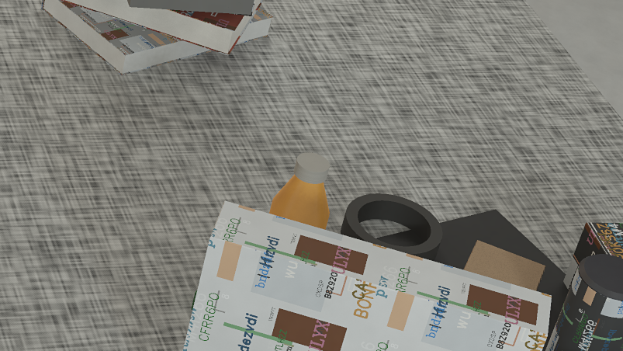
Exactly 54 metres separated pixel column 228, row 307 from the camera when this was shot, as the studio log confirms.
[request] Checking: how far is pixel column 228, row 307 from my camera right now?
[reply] It looks closer to 1.44 metres, so I'd double-check that 54 metres.
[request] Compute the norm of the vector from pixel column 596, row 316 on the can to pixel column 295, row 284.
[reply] About 0.34 metres.
